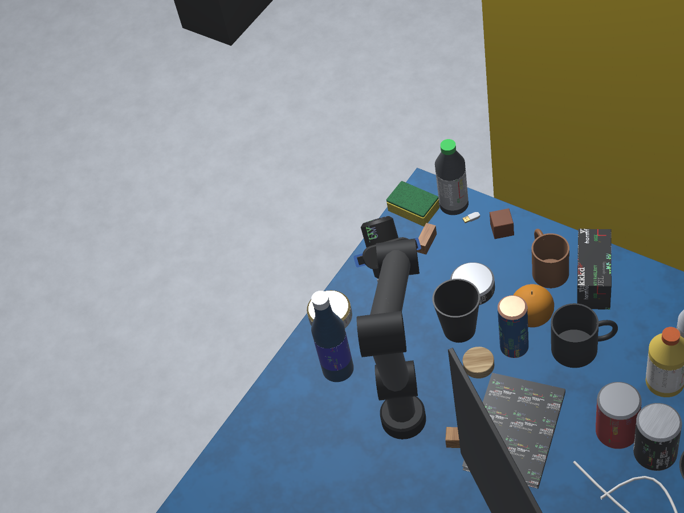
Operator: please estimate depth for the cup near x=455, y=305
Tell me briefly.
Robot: Maybe 2.39m.
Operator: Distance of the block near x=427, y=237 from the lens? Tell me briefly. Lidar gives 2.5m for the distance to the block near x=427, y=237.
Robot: It's 2.5m.
